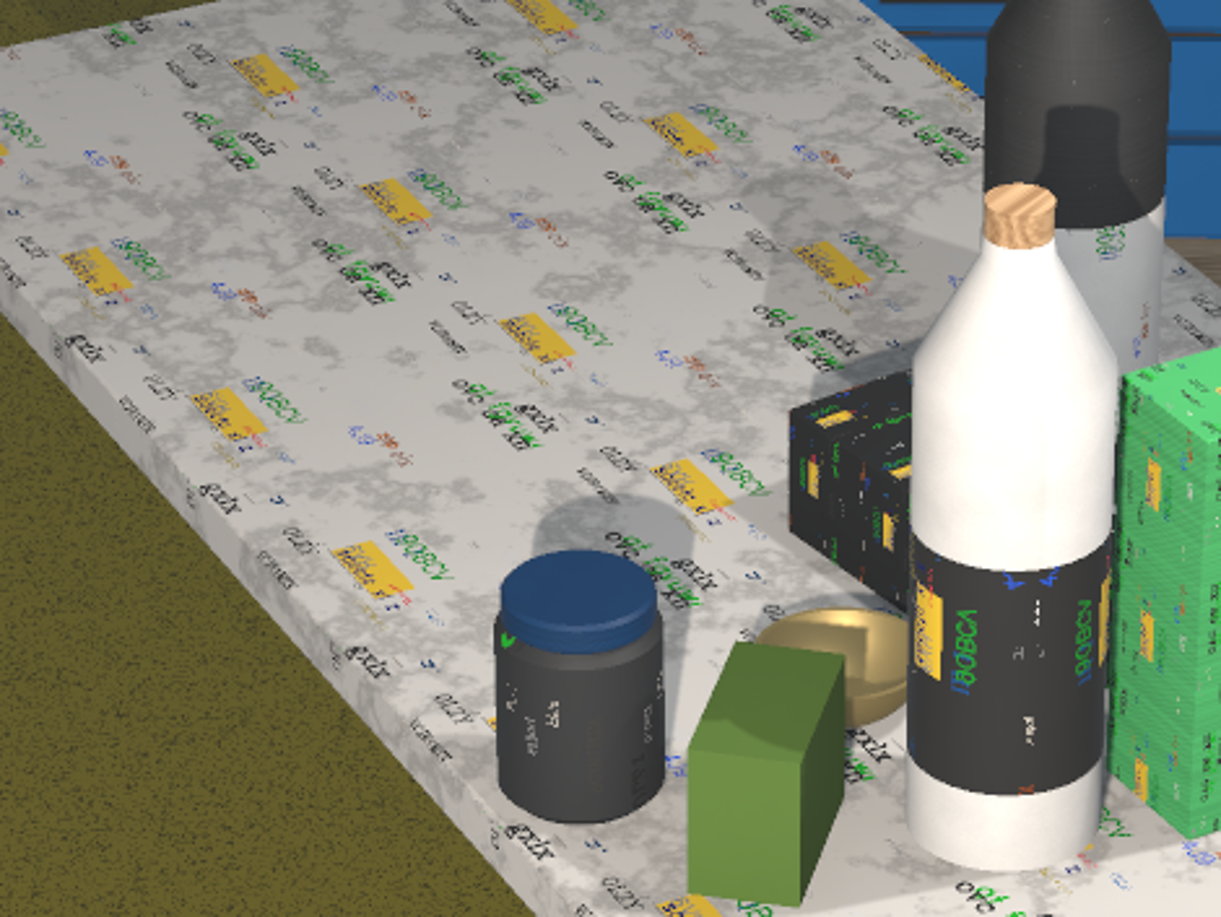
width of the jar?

0.07m.

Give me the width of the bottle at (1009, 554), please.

0.09m.

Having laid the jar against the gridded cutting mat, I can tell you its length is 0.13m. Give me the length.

0.13m.

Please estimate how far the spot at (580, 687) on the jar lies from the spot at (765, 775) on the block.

0.11m.

